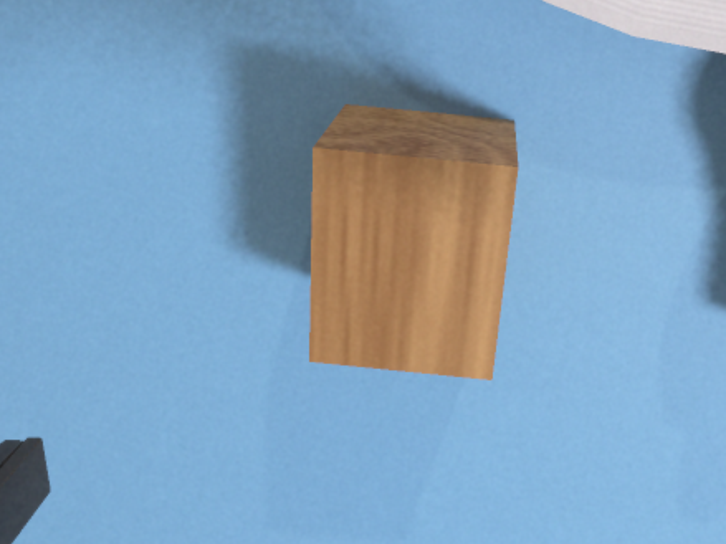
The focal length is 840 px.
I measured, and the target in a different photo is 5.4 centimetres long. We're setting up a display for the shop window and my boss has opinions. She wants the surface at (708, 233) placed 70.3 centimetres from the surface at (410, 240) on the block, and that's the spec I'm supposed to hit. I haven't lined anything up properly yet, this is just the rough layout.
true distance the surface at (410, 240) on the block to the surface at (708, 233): 8.6 centimetres
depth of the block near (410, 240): 18.1 centimetres
